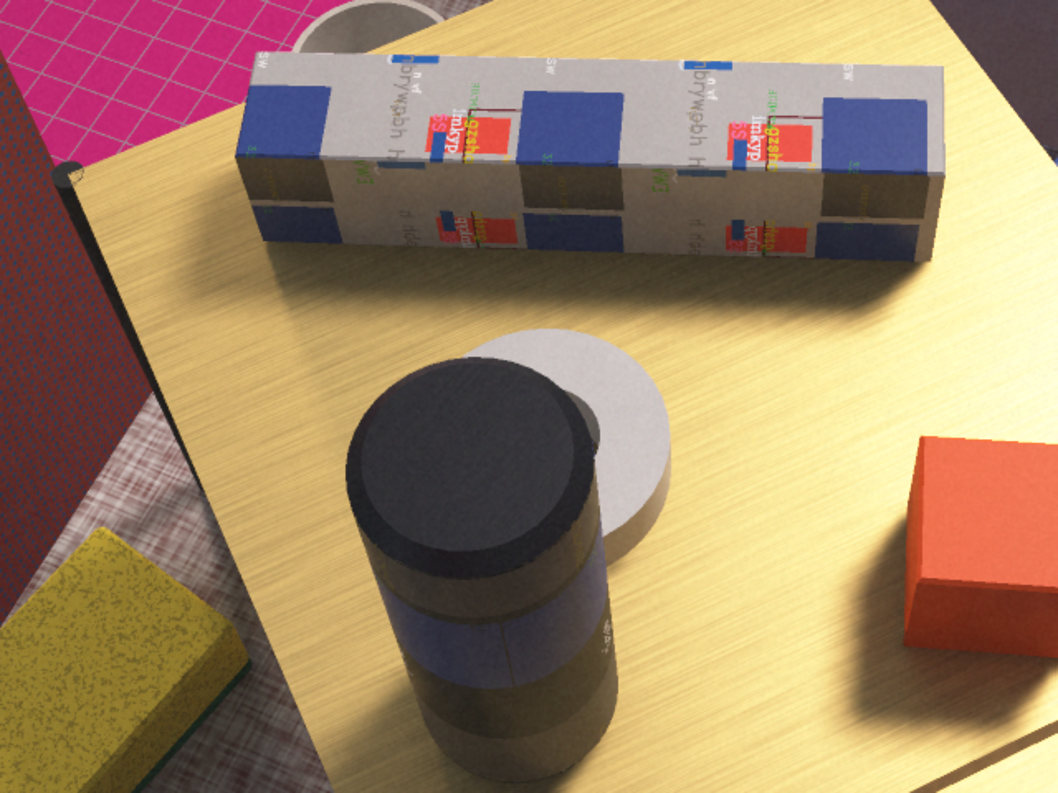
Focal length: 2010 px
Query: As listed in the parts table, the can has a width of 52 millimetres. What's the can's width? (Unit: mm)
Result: 52
